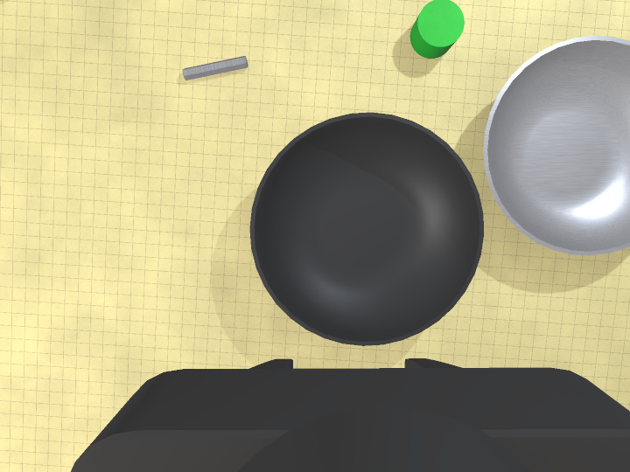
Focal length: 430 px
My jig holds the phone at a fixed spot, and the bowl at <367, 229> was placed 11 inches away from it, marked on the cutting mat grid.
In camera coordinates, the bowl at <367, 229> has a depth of 11 inches.
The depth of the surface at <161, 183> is 11 inches.
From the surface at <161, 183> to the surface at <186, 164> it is 0.8 inches.
